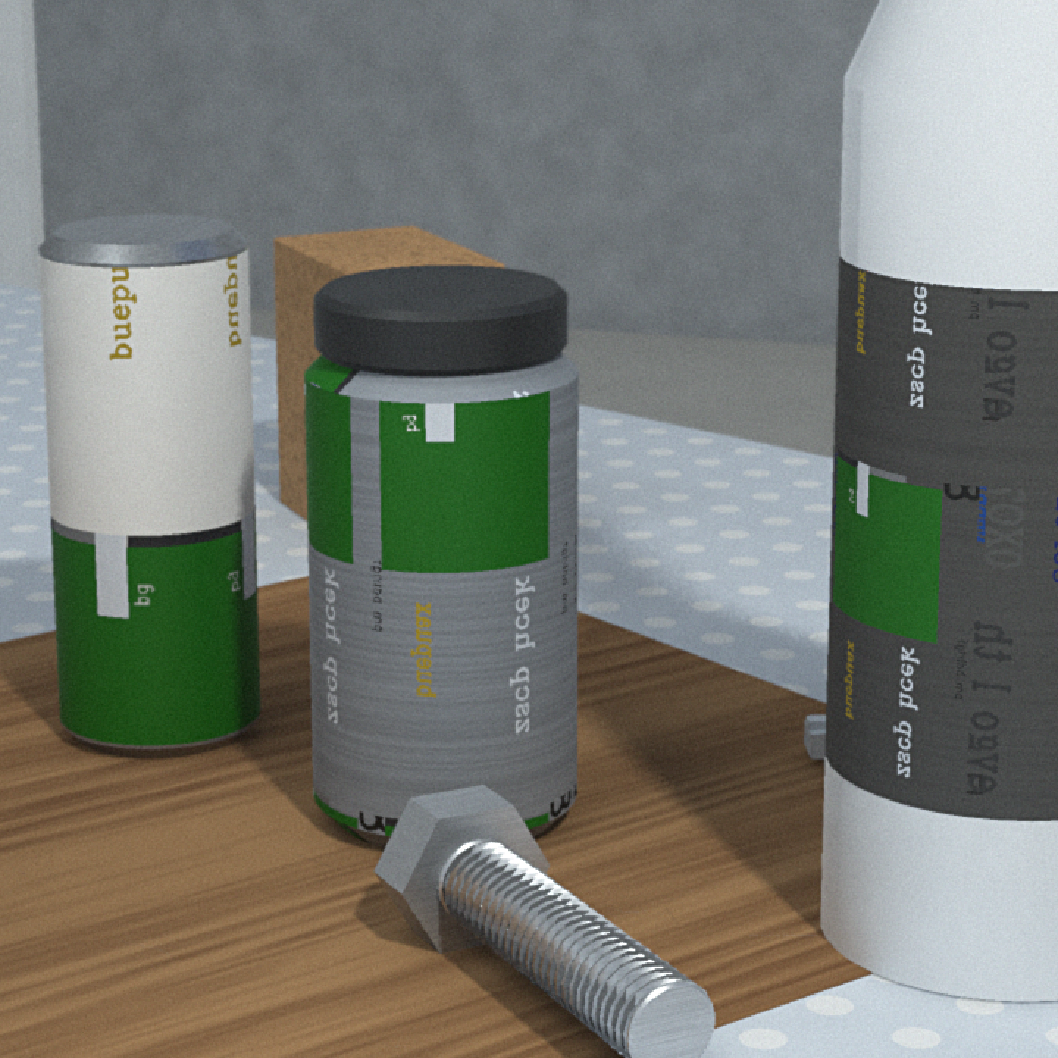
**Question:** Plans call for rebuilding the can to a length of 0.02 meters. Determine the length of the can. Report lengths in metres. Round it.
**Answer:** 0.14

